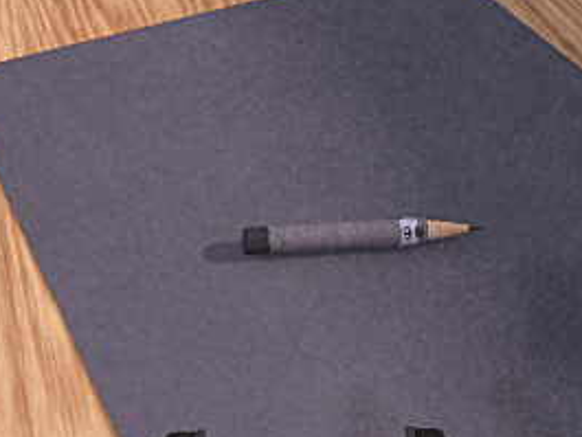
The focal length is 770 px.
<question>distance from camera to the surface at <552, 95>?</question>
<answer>42.9 cm</answer>
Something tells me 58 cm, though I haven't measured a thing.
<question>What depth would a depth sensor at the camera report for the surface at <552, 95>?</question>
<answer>42.9 cm</answer>
